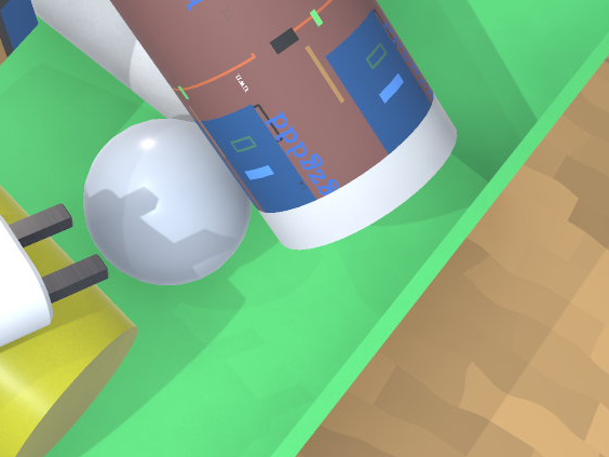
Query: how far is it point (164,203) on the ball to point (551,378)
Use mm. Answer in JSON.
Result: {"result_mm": 172}
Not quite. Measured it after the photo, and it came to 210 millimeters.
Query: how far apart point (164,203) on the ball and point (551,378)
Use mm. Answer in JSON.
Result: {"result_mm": 210}
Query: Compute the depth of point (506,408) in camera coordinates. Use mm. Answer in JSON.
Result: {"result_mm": 611}
